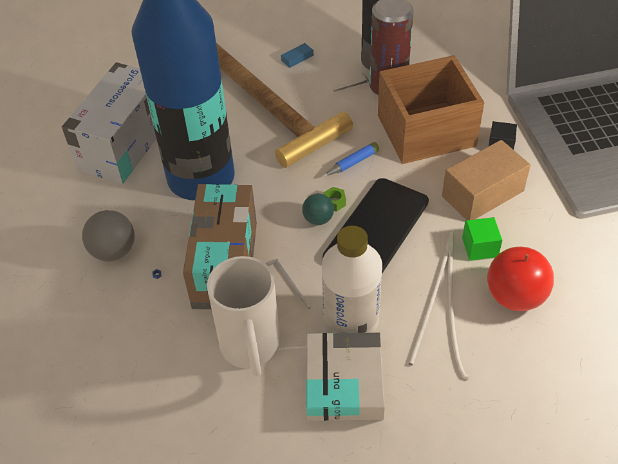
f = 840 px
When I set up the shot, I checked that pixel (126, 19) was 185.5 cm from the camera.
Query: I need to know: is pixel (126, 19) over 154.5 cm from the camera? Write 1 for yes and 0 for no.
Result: 1
